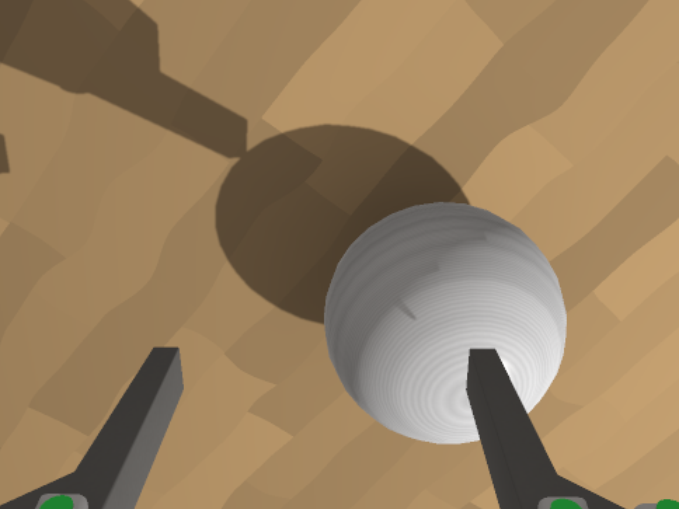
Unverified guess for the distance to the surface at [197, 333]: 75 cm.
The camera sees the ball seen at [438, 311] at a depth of 15 cm.
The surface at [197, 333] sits 22 cm from the camera.
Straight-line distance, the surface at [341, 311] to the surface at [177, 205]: 7 cm.
